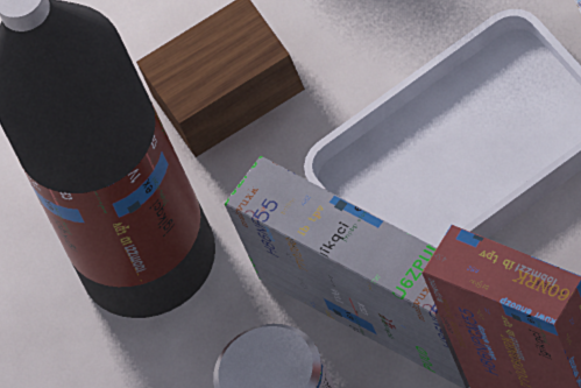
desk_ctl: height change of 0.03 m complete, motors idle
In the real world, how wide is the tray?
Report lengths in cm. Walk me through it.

Distance ≈ 401.9 cm
Opposite edges: (371, 212), (578, 63)
Size in pixels = √((578 − 371)² + (212 − 63)²) = 255 px
Focal length ≈ 6420 px
Physical size = distance × size in pixels ÷ focal length = 401.9 × 255 ÷ 6420 = 16.0 cm
